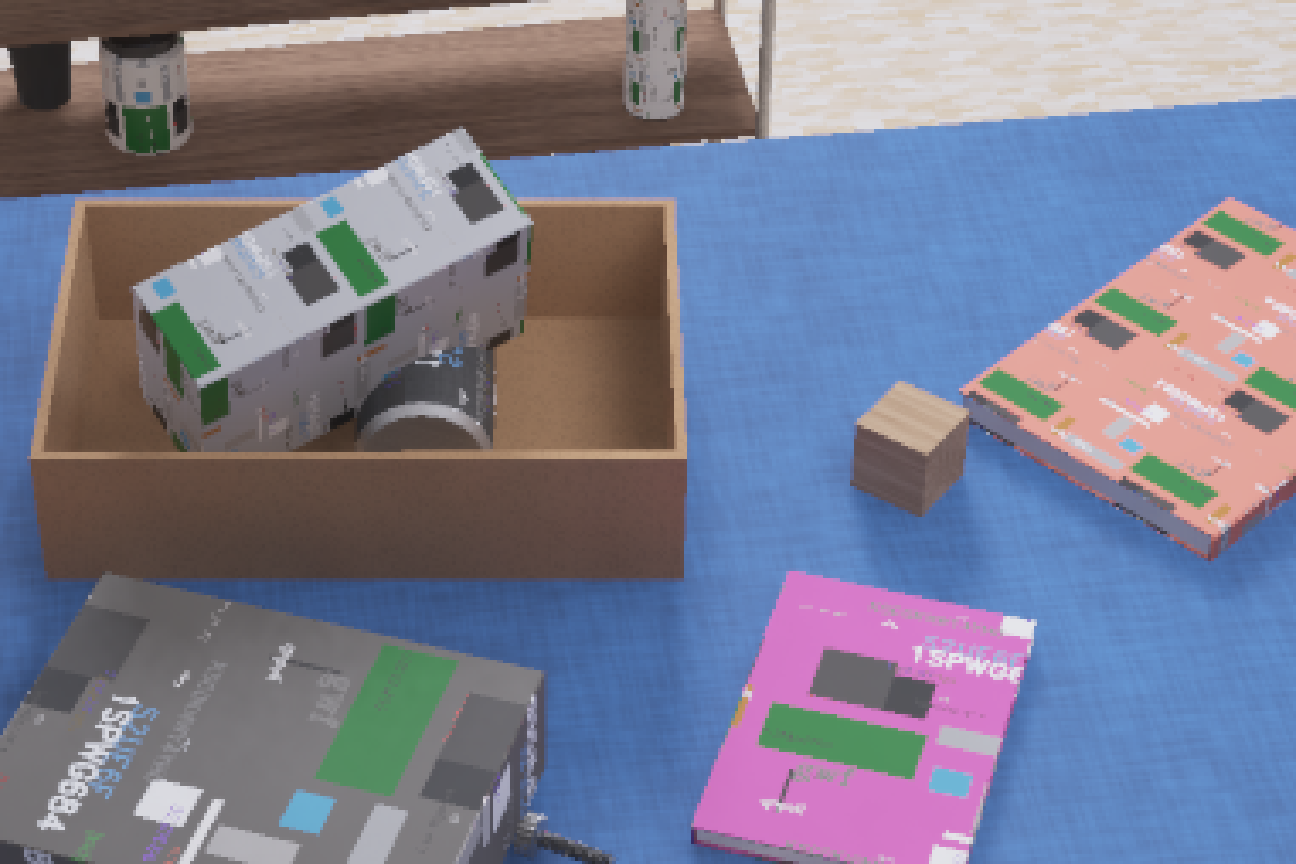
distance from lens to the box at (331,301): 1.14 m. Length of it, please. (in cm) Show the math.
Depth = 114.0 cm (given)
Opposite edges: (147, 401), (521, 214)
Size in pixels = sqrt((521 - 147)^2 + (401 - 214)^2) = 418 px
Focal length ≈ 3260 px
True size = depth * size in pixels / focal length = 114.0 * 418 / 3260 = 14.6 cm
